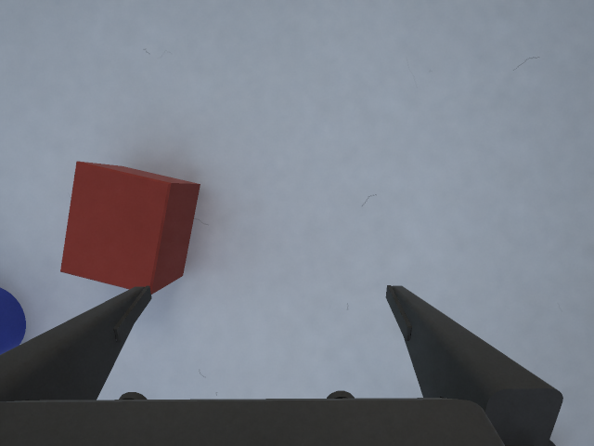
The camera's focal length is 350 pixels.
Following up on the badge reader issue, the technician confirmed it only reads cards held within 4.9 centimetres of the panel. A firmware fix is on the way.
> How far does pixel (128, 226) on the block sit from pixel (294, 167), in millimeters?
78 mm
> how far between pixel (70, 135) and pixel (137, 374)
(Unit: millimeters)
131 mm
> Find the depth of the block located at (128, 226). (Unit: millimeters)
143 mm
